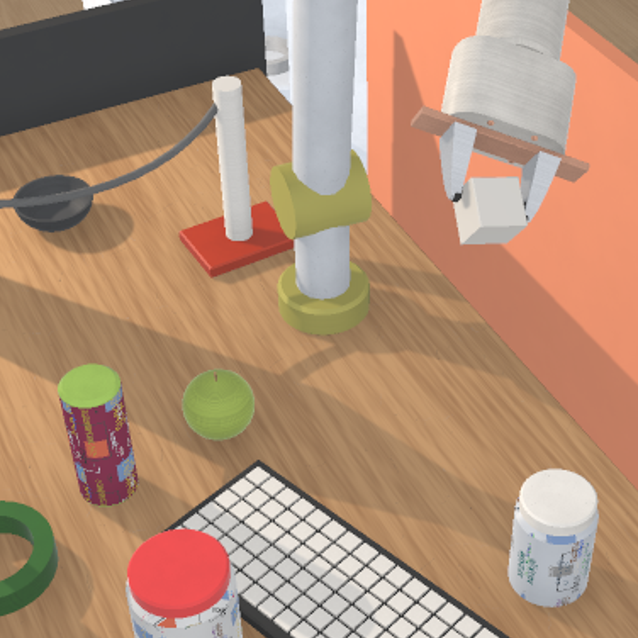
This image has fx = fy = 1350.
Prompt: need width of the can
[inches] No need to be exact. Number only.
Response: 2

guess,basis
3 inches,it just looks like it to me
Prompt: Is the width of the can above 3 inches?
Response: no

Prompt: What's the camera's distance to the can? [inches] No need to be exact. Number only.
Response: 46

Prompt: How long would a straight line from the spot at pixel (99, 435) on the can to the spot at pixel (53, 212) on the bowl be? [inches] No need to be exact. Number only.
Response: 18

